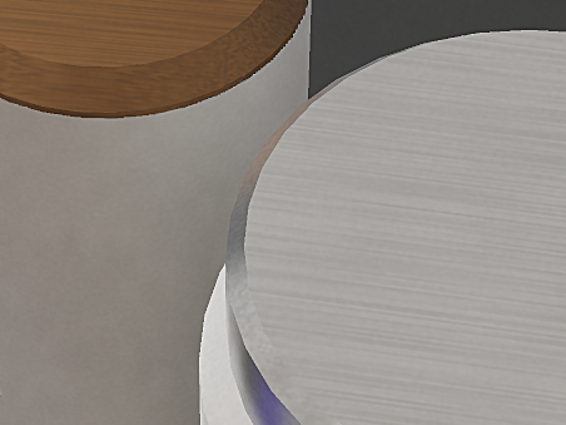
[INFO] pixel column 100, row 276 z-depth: 30 cm
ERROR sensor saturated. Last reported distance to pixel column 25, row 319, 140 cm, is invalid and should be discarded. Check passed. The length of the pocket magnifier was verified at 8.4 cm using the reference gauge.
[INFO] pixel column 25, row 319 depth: 31 cm
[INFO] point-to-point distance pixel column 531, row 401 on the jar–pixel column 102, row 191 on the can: 8 cm
